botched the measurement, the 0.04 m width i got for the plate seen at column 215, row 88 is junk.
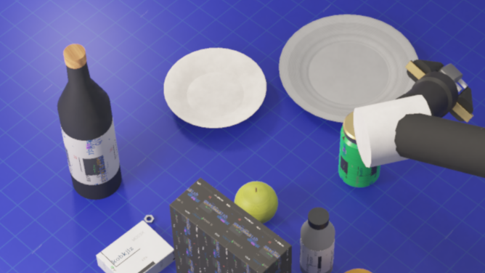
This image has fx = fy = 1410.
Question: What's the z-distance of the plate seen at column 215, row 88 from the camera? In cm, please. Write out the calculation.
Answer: Actual size: about 16.2 cm
Edge pixels: (164, 87), (266, 87)
Apparent size = 266 - 164 = 102 px
Distance = focal length * actual size / apparent size = 1410 * 16.2 / 102 = 223.9 cm
